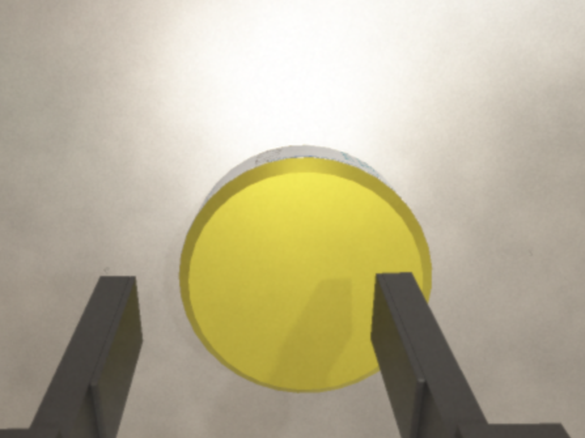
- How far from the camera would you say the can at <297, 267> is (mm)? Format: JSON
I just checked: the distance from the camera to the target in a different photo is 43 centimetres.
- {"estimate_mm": 192}
